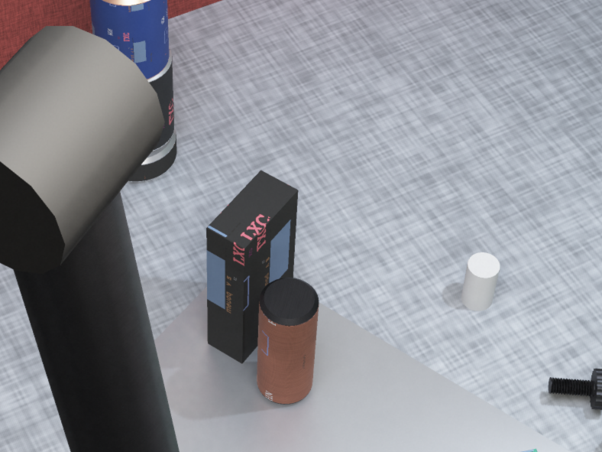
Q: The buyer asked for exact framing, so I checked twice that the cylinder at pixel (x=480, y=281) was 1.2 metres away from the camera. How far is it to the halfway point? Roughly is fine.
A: 0.6 metres
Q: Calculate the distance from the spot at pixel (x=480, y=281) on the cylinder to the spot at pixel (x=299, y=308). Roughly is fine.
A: 0.2 metres
